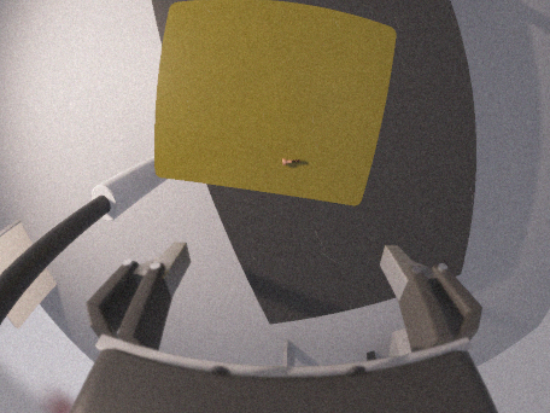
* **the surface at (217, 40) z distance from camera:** 31 cm.
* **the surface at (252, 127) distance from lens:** 38 cm.
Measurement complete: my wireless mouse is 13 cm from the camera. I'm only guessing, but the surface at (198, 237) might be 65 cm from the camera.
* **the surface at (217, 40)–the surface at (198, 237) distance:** 119 cm.
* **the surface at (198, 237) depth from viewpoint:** 135 cm.
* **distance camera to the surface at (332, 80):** 34 cm.
